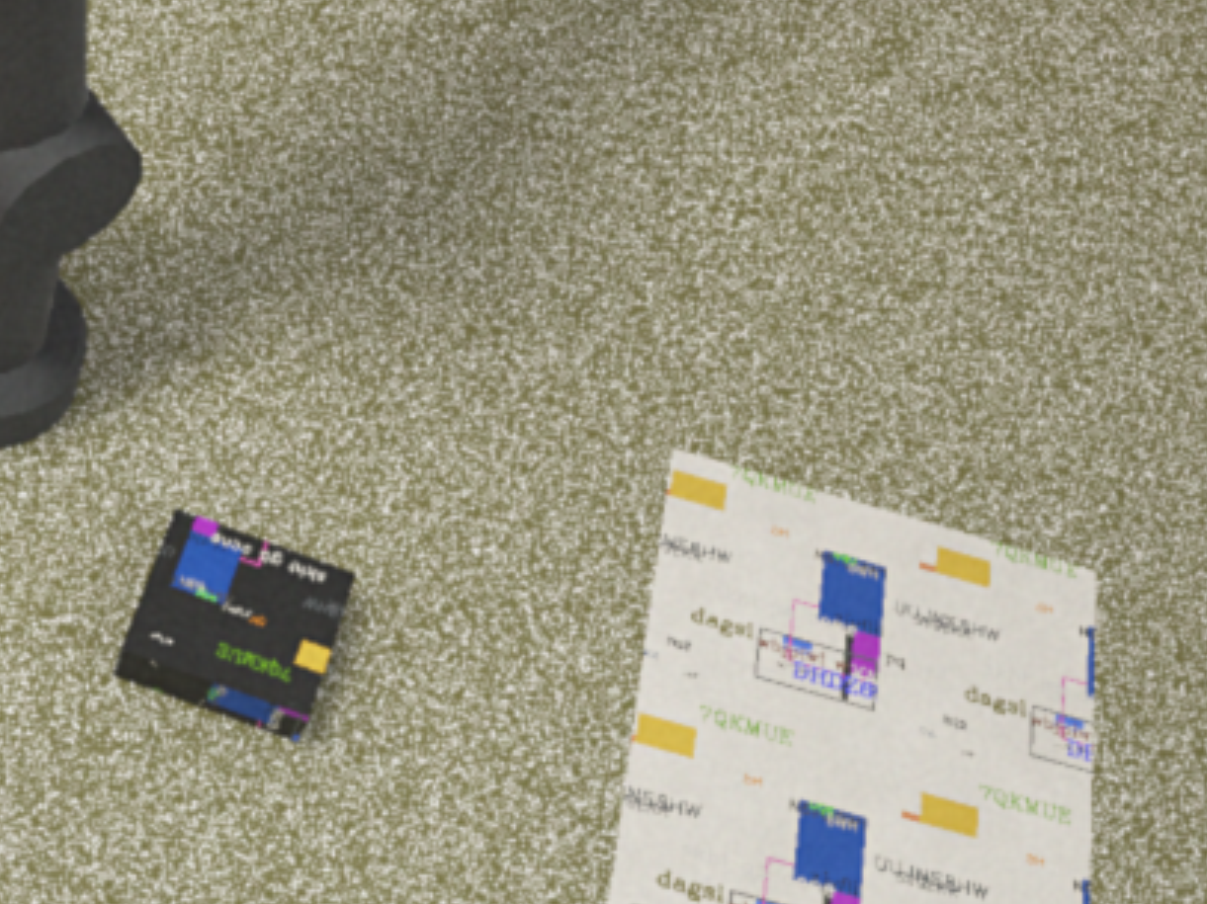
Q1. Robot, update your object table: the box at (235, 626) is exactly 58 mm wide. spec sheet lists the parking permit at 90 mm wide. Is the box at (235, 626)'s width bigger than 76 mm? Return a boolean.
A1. false

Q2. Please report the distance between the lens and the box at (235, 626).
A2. 754 mm

